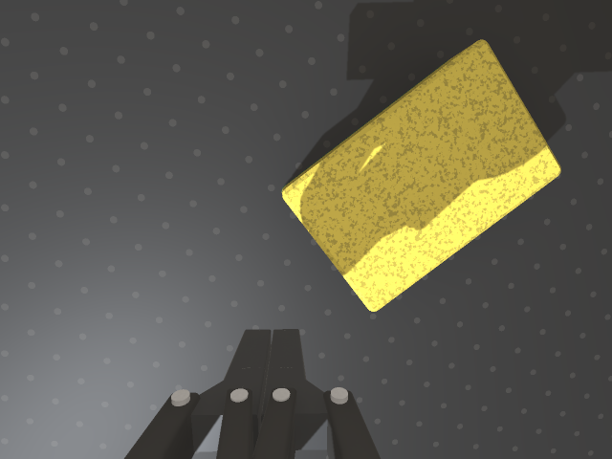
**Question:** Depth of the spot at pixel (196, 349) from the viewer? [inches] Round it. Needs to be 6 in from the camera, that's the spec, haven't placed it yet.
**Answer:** 7

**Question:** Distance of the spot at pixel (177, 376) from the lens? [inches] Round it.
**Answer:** 7

